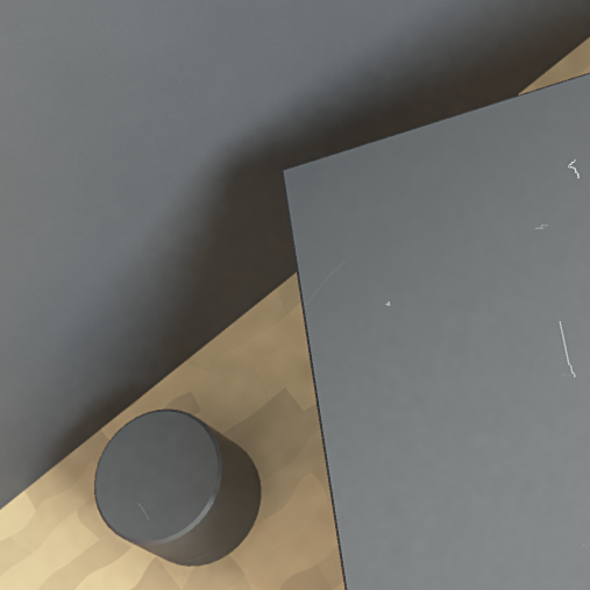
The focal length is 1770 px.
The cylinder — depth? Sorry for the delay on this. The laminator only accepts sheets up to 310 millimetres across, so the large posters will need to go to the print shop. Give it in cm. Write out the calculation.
Actual size ≈ 4.0 cm
Opposite edges: (104, 450), (252, 524)
Apparent size = √((252 − 104)² + (524 − 450)²) = 165 px
Depth = focal length × actual size / apparent size = 1770 × 4.0 / 165 = 42.9 cm
